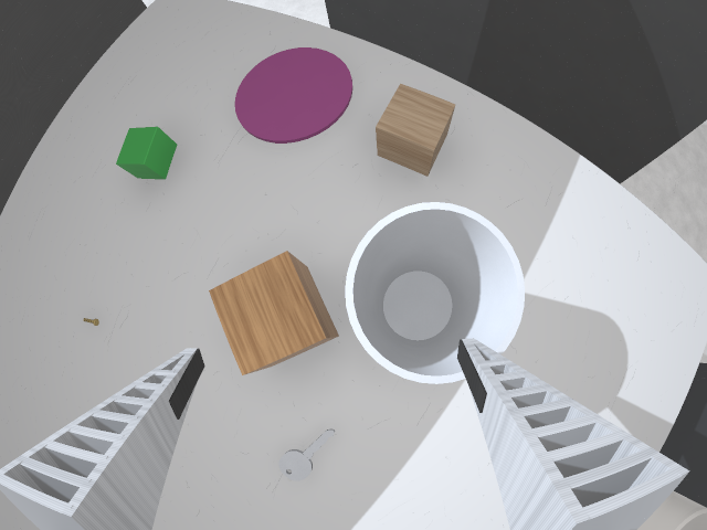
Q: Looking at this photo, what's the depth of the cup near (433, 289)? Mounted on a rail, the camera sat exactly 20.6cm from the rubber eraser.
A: 21.6cm
